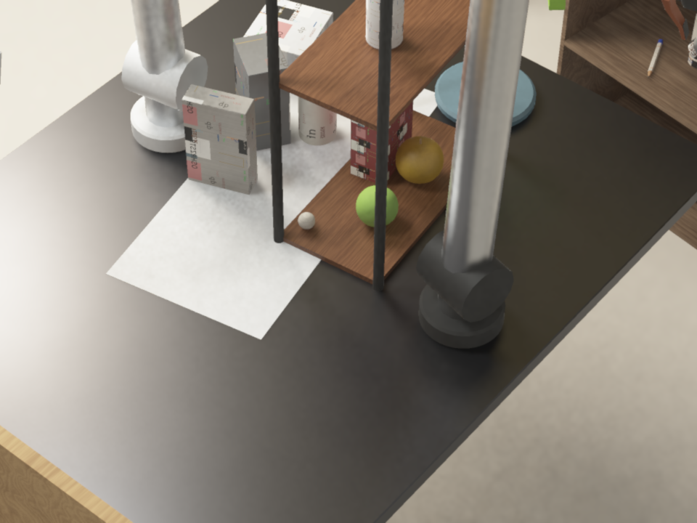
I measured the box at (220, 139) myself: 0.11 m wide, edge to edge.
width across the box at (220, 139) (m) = 0.11
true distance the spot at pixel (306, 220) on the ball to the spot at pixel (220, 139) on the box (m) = 0.18
